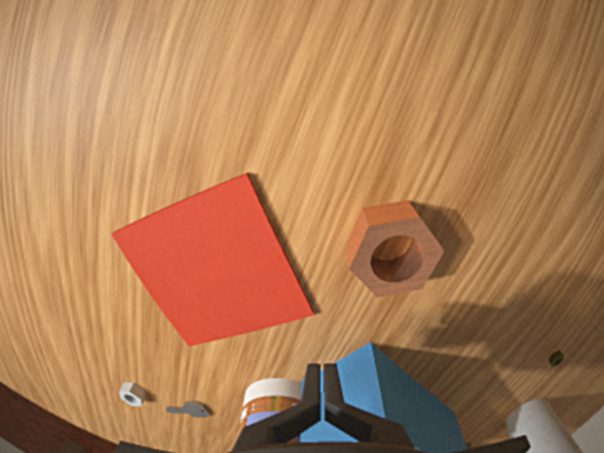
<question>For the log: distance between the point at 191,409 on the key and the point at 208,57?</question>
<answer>approx. 24.6 cm</answer>
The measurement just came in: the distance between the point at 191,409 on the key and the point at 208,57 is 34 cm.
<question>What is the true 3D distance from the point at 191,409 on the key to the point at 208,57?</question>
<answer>34 cm</answer>
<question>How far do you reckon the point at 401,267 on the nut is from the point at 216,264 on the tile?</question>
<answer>approx. 12.9 cm</answer>
